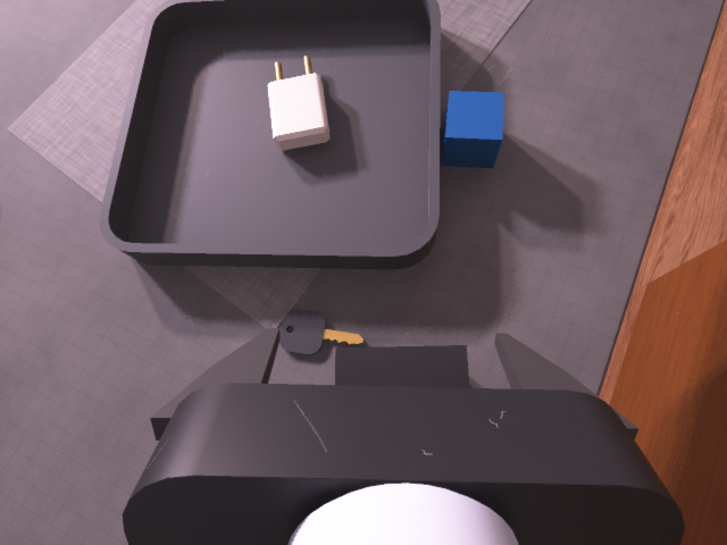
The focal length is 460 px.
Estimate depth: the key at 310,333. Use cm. 24.8cm
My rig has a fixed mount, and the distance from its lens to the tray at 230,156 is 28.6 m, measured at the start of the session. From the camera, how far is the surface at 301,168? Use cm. 27.8cm
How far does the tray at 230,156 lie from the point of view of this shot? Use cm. It looks closer to 28.6cm, so I'd double-check that 28.6 m.
